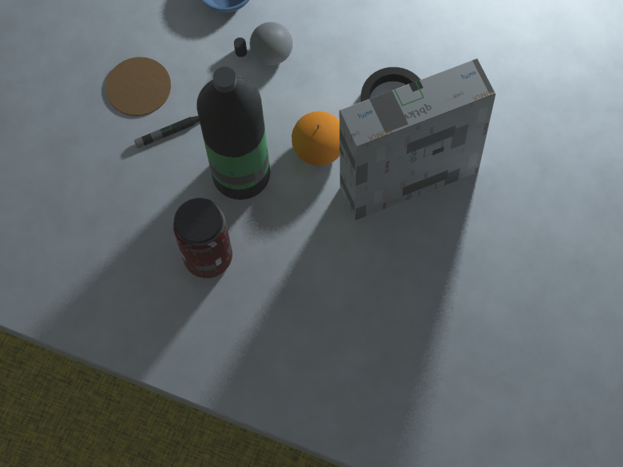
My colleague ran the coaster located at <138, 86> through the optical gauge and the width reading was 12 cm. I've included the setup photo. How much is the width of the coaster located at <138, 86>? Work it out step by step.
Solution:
Actual size = 12.0 cm (given)
No estimate is needed, so the answer is 12.0 cm.
